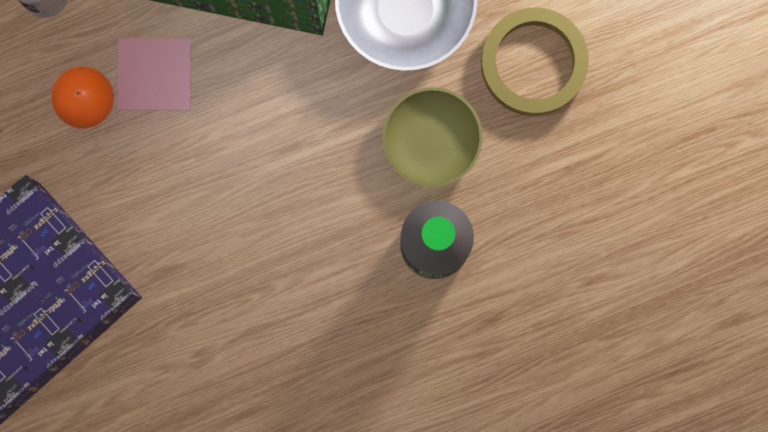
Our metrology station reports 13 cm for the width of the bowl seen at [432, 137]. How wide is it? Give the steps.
Actual span = 13.0 cm (from the question)
So the width is 13.0 cm.
